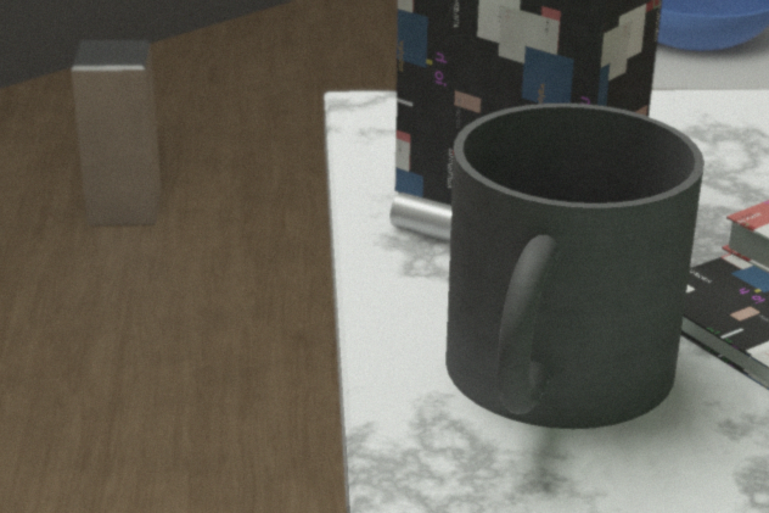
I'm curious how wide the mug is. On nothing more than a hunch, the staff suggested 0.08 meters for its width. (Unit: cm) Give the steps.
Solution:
Distance ~ 50.5 cm
Opposite edges: (449, 261), (688, 271)
Apparent size = sqrt((688 - 449)**2 + (271 - 261)**2) = 239 px
Focal length ~ 1530 px
Real size = distance * apparent size / focal length = 50.5 * 239 / 1530 = 7.9 cm
